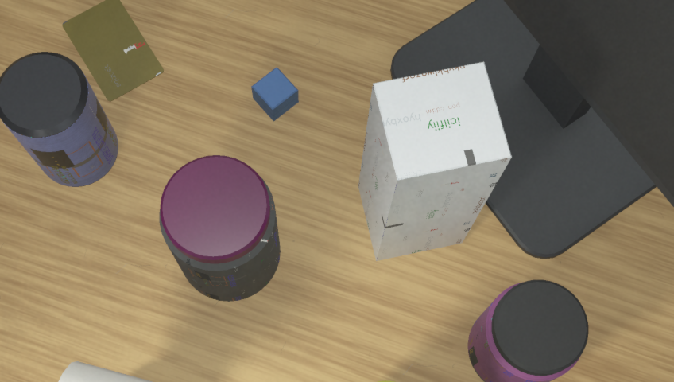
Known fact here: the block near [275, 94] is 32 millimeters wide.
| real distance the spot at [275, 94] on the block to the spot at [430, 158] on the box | 244 millimeters |
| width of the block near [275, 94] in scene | 32 millimeters |
